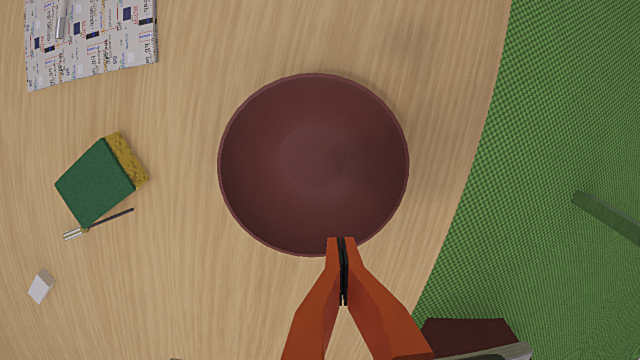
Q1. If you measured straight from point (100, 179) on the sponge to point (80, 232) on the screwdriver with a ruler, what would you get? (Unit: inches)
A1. About 4 in.

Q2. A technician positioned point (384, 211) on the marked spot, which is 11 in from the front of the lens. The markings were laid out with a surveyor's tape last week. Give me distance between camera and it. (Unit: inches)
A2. 11 in.

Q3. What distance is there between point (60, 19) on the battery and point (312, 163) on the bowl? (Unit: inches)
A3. About 12 in.

